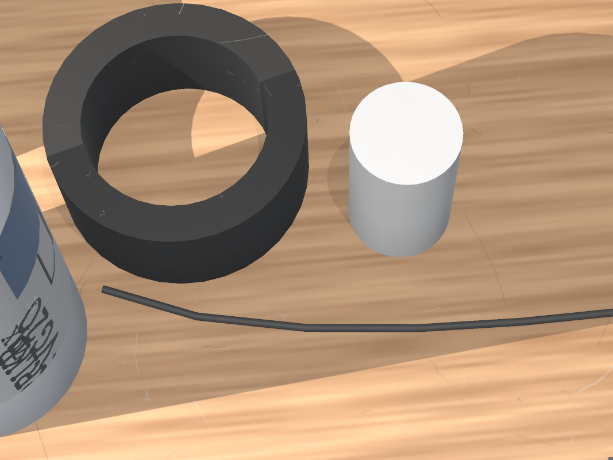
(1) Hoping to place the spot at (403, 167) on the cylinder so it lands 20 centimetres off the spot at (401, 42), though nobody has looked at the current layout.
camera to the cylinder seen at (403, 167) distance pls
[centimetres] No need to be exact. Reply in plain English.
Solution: 58 centimetres from the camera.
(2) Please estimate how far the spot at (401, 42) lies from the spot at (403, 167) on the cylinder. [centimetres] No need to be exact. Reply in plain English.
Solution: My estimate is 12 centimetres.
